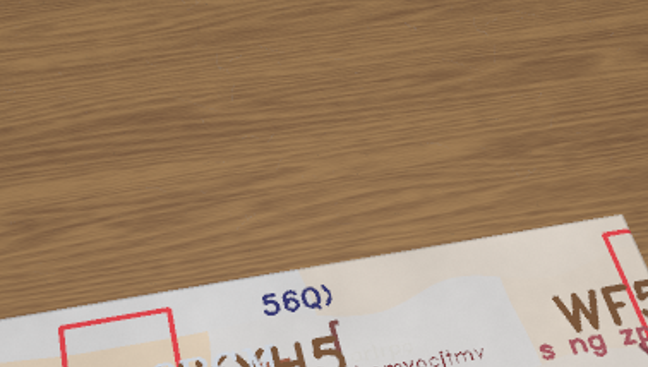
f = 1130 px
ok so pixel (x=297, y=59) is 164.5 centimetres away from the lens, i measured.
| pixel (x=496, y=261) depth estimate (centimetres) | 54.4 |
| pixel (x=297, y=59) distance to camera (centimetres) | 164.5 |
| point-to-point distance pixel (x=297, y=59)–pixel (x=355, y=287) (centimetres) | 113.9 |
